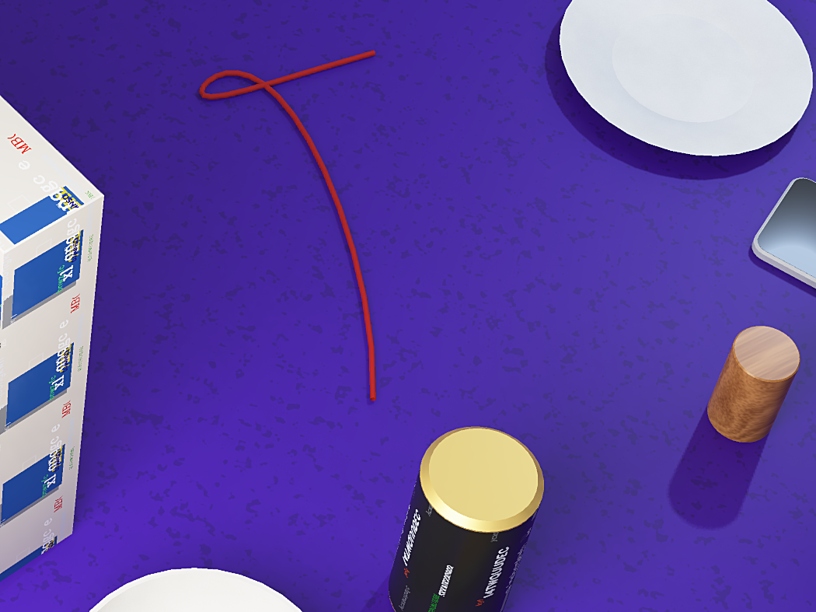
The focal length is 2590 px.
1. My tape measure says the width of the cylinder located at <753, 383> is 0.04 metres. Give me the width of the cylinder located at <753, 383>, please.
The span of the cylinder located at <753, 383> from edge to edge is 0.04 metres.
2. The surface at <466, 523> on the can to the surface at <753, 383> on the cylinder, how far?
The surface at <466, 523> on the can and the surface at <753, 383> on the cylinder are 0.25 metres apart.
